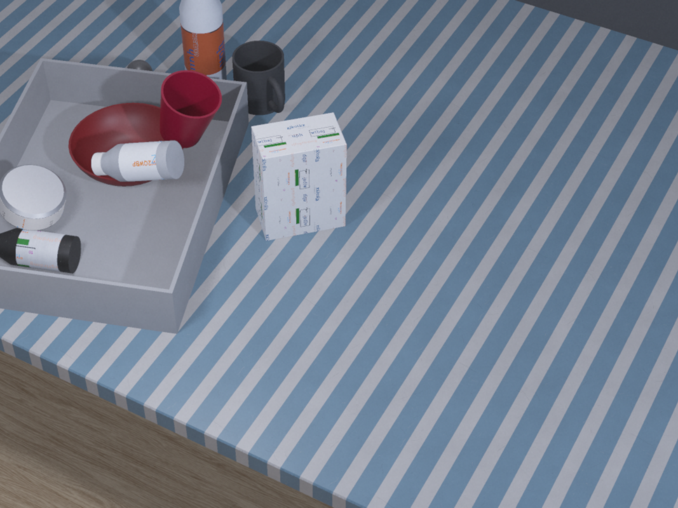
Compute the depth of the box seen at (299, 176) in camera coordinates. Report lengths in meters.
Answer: approximately 1.66 m
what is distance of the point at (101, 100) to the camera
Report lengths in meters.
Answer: approximately 1.9 m
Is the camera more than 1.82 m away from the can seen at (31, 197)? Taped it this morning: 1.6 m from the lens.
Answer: no
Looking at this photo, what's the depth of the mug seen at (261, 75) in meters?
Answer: approximately 1.78 m
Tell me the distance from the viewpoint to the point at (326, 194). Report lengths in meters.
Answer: approximately 1.63 m
